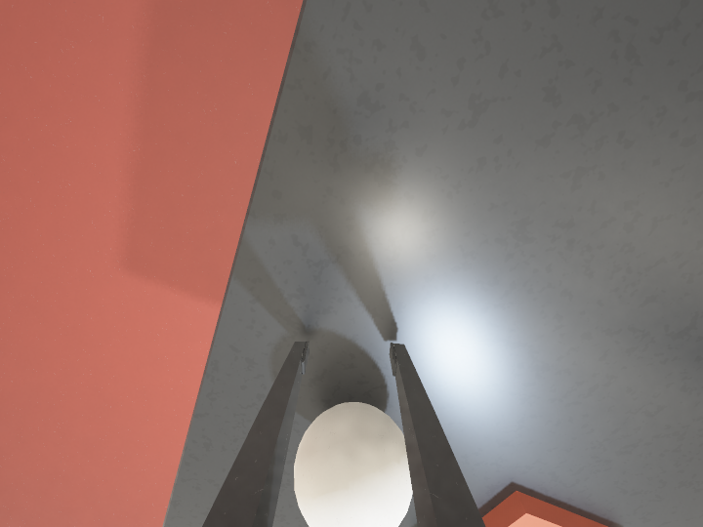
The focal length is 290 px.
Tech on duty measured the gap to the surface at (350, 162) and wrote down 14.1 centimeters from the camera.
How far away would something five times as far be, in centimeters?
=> 70.5
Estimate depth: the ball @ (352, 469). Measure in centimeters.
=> 14.5
